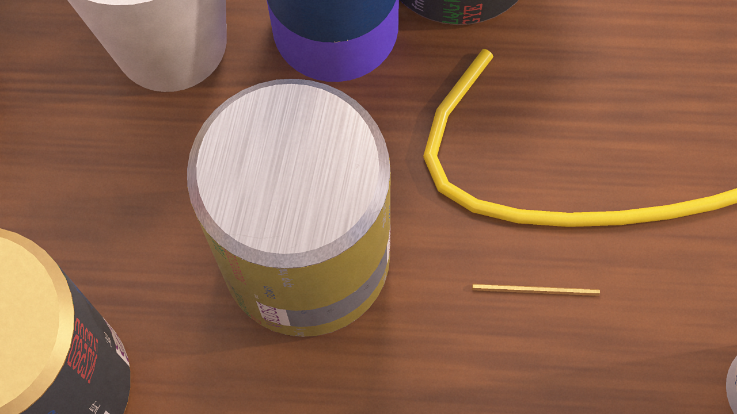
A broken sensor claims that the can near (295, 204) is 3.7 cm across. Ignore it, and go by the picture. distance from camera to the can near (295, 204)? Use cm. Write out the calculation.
Real size ≈ 7.1 cm
Edge pixels: (193, 207), (390, 207)
Apparent size = 390 - 193 = 197 px
Focal length ≈ 1240 px
Distance = focal length × real size / apparent size = 1240 × 7.1 / 197 = 44.7 cm
